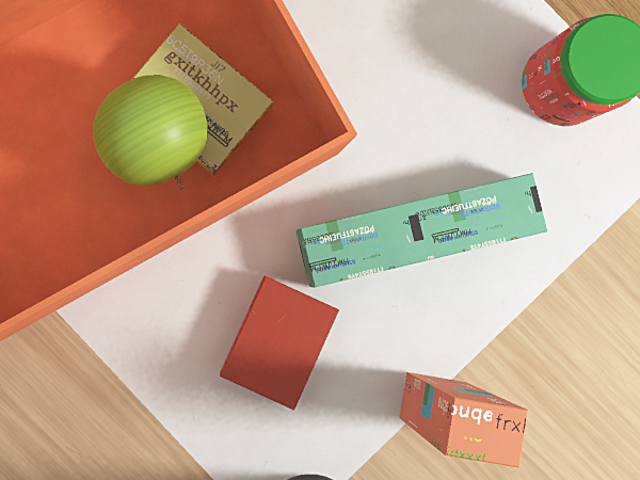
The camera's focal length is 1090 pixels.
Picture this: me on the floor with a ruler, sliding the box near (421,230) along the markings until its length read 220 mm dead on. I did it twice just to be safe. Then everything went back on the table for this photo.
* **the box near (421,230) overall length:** 220 mm.
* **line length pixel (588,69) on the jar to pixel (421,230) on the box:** 199 mm.
